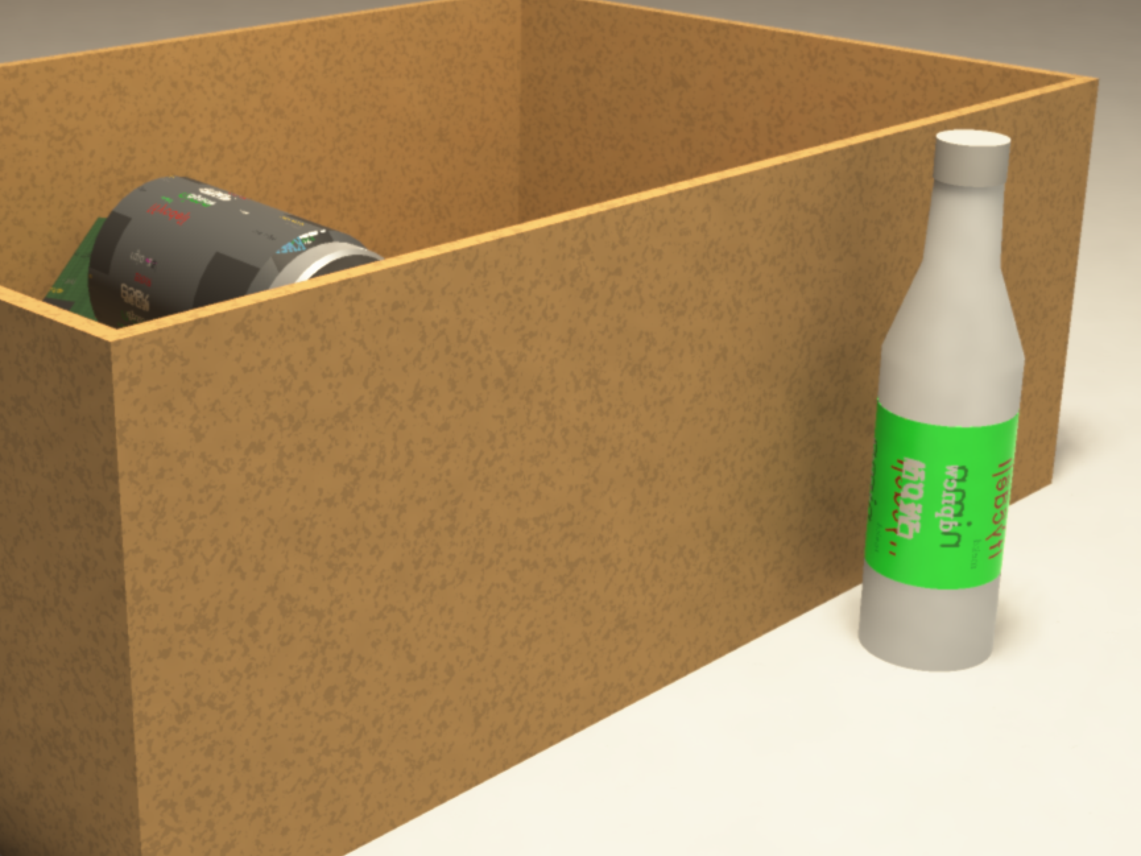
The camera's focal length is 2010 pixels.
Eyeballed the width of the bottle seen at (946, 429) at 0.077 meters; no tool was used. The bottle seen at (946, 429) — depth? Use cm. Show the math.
Real span ≈ 5.9 cm
Edges: (877, 394), (1018, 406)
Span in the image = √((1018 − 877)² + (406 − 394)²) = 142 px
Distance = focal length × real span ÷ span in the image = 2010 × 5.9 ÷ 142 = 83.5 cm
